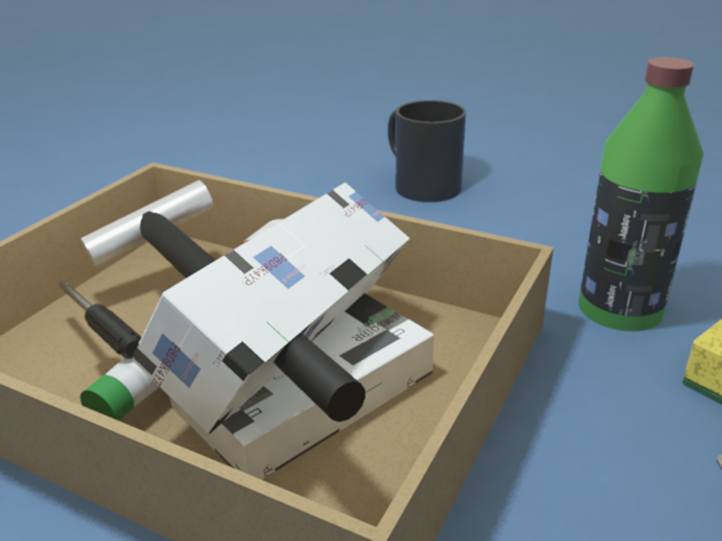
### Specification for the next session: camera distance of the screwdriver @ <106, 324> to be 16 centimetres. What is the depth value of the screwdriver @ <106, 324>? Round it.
49 centimetres

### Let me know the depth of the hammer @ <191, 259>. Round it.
51 centimetres

